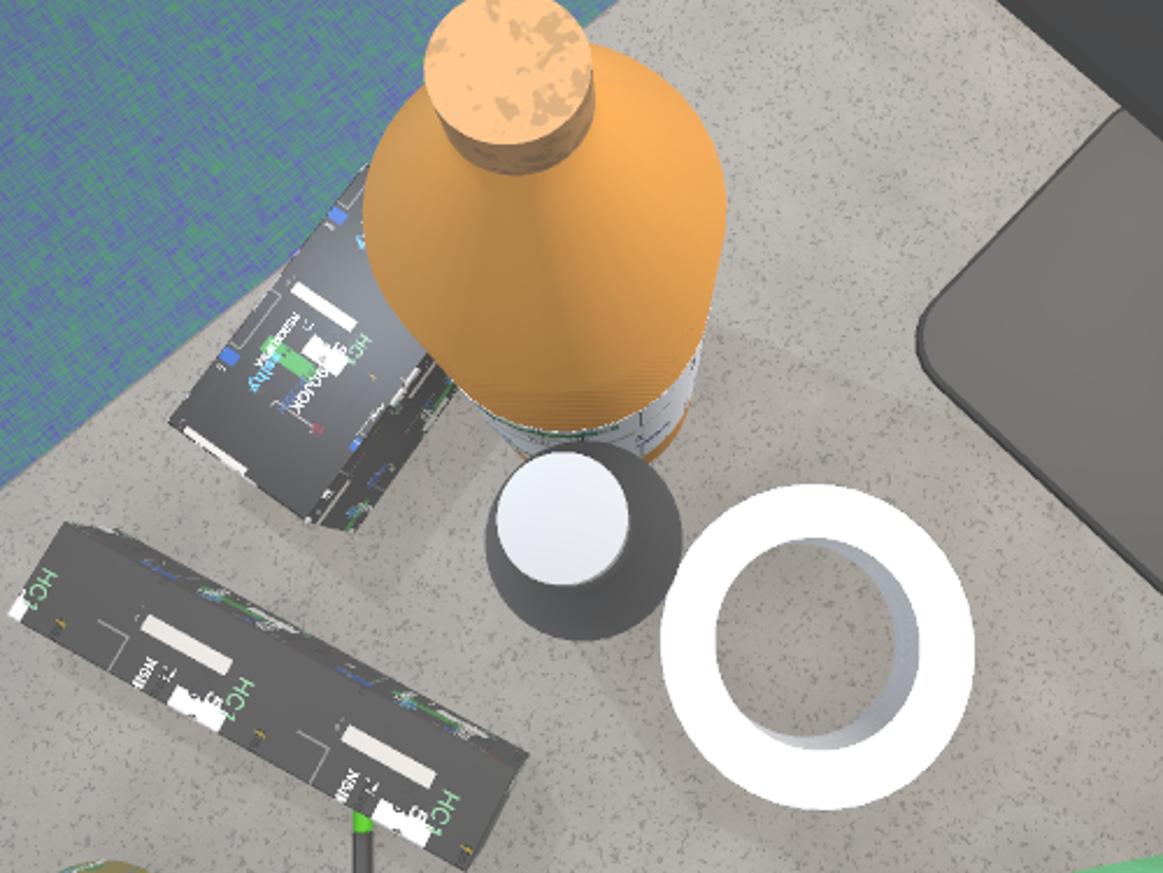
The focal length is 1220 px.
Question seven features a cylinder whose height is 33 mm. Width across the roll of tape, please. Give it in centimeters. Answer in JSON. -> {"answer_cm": 11.5}
